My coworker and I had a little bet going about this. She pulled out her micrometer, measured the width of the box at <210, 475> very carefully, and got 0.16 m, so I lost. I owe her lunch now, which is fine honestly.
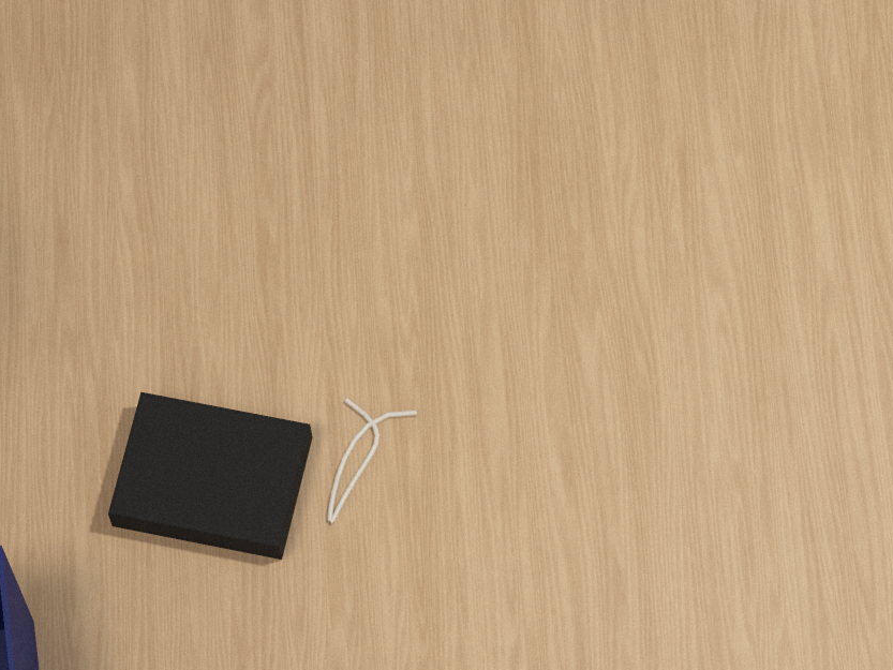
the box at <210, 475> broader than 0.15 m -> Yes
